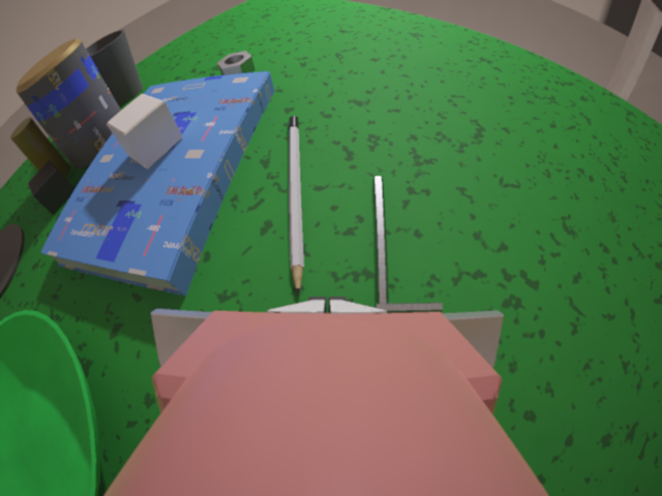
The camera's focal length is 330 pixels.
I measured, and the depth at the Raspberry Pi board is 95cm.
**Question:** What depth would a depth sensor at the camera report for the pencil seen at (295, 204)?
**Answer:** 19.4cm

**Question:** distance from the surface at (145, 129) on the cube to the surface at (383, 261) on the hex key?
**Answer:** 17.4cm

